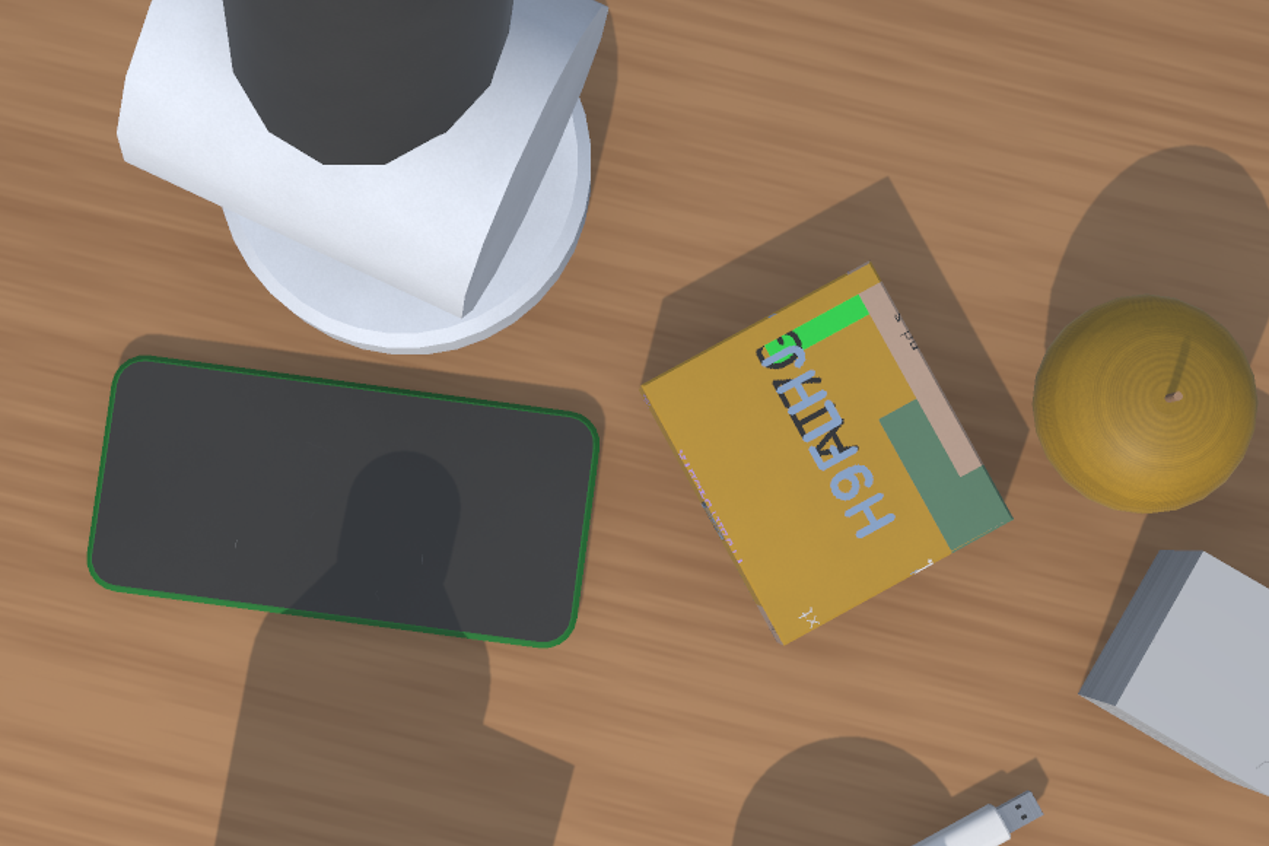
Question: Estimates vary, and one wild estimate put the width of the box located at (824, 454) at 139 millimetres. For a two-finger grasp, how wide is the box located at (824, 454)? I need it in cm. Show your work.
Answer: Depth ≈ 69.9 cm
Edges: (709, 516), (941, 389)
Apparent size = sqrt((941 - 709)^2 + (516 - 389)^2) = 264 px
Focal length ≈ 2340 px
Actual size = depth * apparent size / focal length = 69.9 * 264 / 2340 = 7.9 cm
